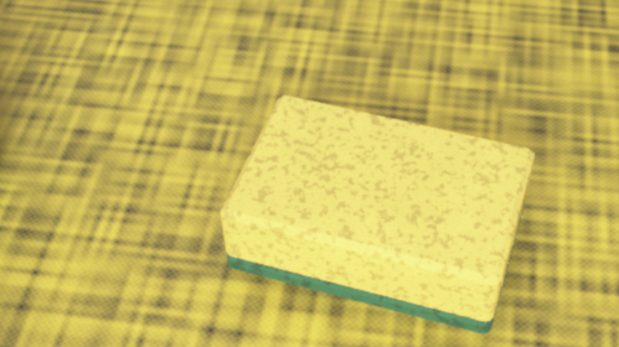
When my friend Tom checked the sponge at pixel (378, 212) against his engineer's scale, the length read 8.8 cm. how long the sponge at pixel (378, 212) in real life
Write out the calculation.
True size ≈ 8.8 cm, as given
No estimate is needed, so the answer is 8.8 cm.
